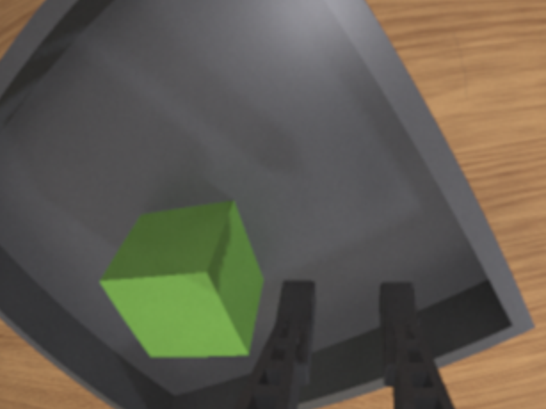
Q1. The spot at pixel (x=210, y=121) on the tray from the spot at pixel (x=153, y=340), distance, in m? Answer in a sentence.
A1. It comes to 0.066 m.

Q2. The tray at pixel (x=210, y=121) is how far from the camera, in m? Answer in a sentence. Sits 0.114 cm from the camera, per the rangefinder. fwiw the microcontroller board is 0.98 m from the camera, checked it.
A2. About 0.114 m, going by the photo. Is 0.114 cm a typo?

